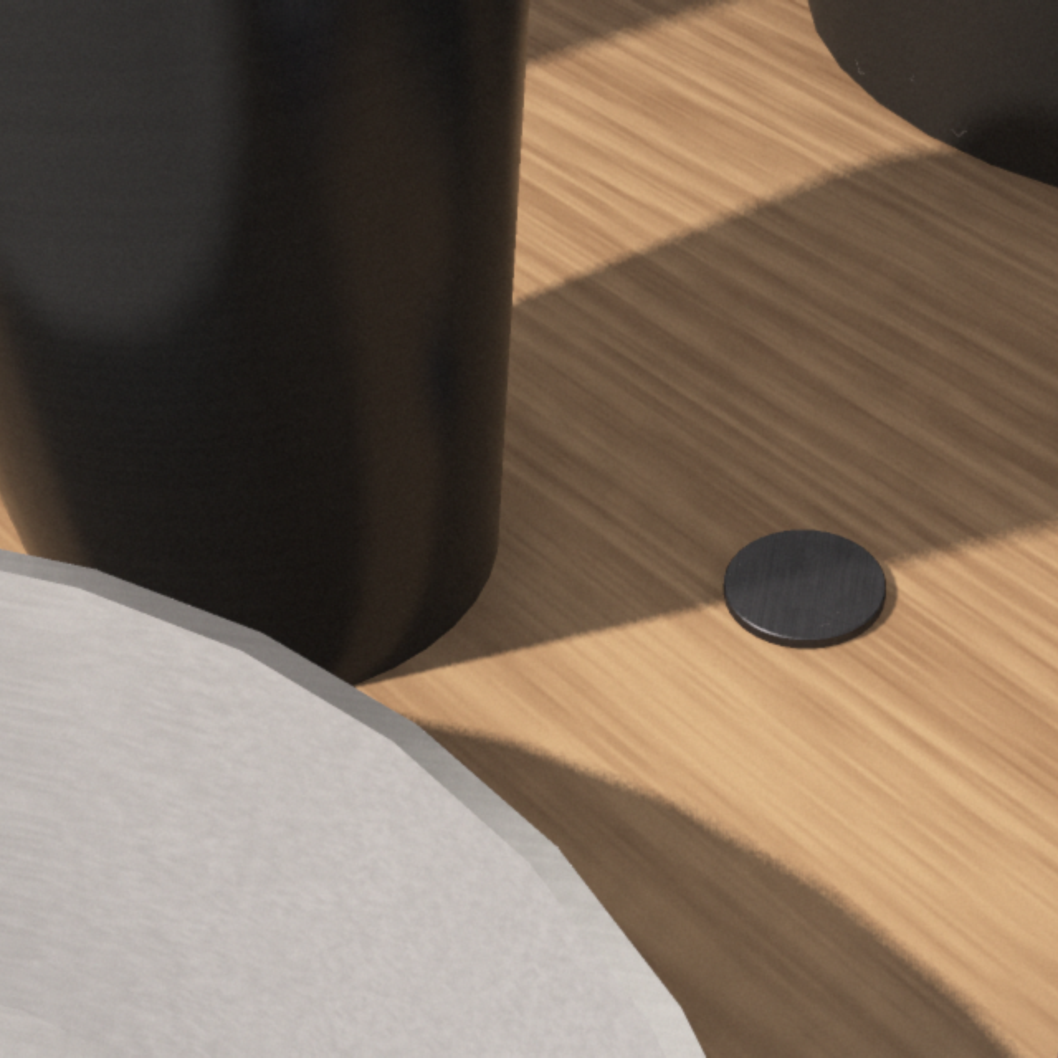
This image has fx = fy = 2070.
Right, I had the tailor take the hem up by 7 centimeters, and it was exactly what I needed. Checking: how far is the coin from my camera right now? 27.6 centimeters
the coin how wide 2.1 centimeters
